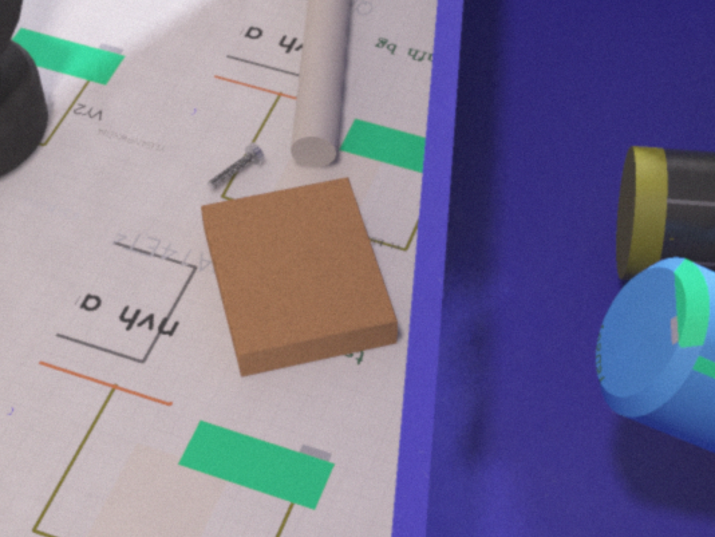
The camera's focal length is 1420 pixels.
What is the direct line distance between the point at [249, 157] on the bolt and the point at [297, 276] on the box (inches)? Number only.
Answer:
3.8
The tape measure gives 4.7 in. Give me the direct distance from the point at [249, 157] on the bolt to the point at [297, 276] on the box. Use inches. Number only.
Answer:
4.7
